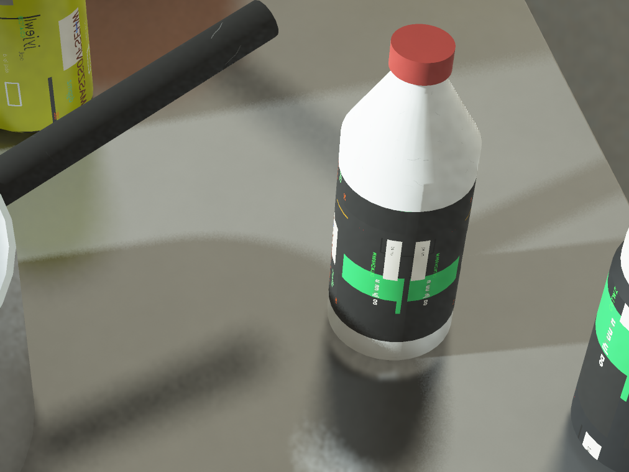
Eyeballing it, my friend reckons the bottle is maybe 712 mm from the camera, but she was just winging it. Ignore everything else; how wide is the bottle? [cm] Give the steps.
Distance from the camera ~ 65.8 cm
Opposite edges: (336, 186), (472, 197)
Size in pixels = sqrt((472 - 336)**2 + (197 - 186)**2) = 136 px
Focal length ~ 1340 px
Actual size = distance from the camera * size in pixels / focal length = 65.8 * 136 / 1340 = 6.7 cm
